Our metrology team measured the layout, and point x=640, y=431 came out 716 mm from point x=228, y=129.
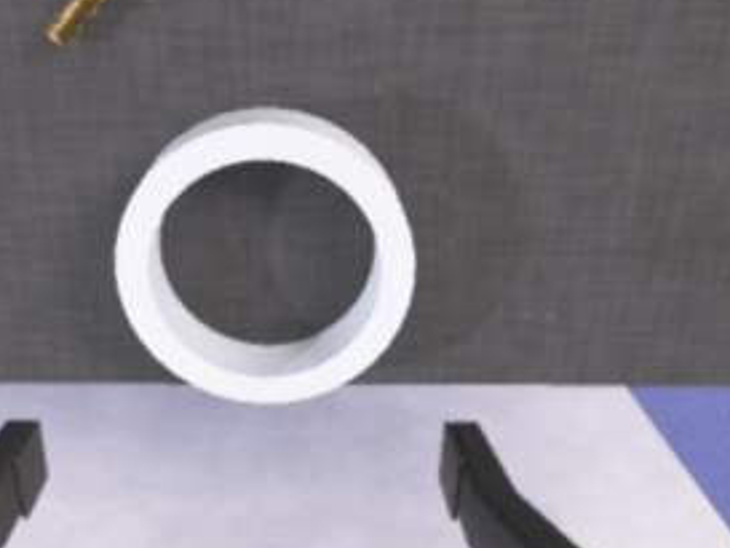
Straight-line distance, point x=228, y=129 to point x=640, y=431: 716 mm.
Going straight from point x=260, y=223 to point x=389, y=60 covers 67 mm.
